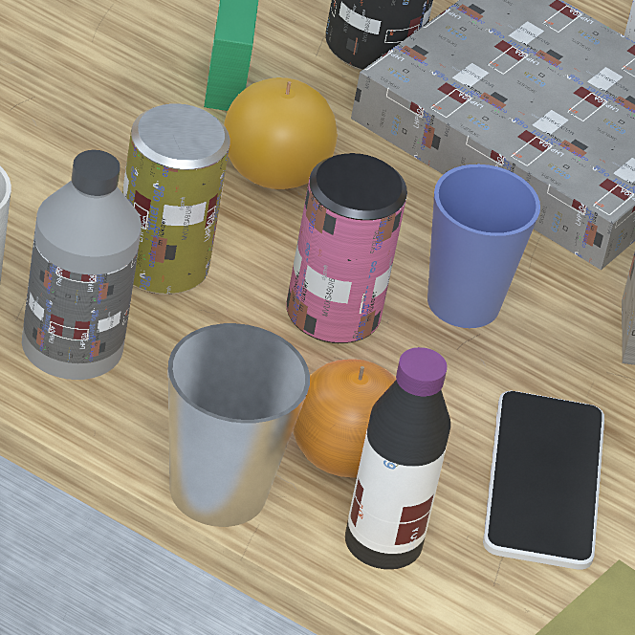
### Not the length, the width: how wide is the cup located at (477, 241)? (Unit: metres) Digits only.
0.06

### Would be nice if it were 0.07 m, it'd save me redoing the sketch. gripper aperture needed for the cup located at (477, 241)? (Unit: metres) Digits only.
0.06

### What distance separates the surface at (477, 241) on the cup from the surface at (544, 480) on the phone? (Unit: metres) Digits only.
0.17

